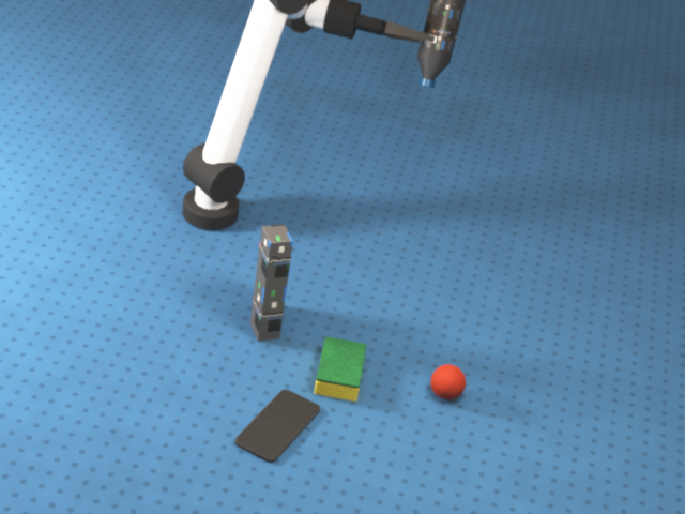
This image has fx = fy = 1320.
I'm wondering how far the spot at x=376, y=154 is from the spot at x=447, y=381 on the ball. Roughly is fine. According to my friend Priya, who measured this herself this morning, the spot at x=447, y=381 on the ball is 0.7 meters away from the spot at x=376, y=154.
0.7 meters

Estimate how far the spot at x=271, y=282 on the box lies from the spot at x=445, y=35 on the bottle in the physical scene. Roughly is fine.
0.7 meters

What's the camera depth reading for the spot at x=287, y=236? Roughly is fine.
2 meters

